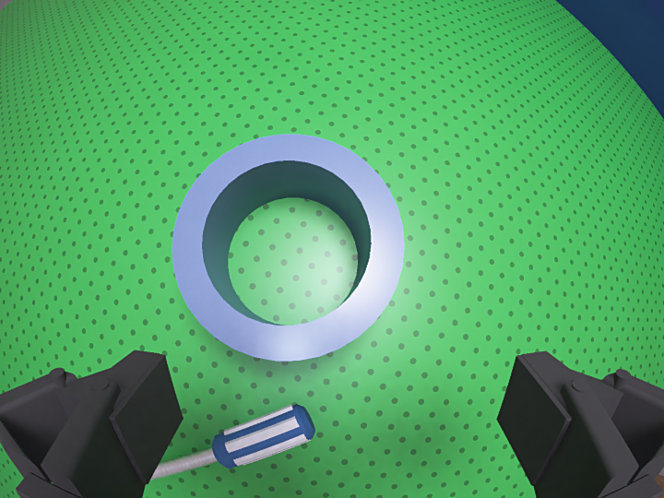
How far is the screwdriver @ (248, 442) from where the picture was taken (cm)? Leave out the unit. 14.7
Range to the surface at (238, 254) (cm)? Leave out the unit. 19.1
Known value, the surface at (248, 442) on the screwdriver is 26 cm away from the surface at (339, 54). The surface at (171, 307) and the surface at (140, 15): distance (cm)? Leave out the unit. 28.4
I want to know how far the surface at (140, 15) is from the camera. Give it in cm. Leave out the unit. 23.3
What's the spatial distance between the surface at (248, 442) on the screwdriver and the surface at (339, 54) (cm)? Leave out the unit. 26
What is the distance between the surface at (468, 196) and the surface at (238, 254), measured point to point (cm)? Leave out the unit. 14.7
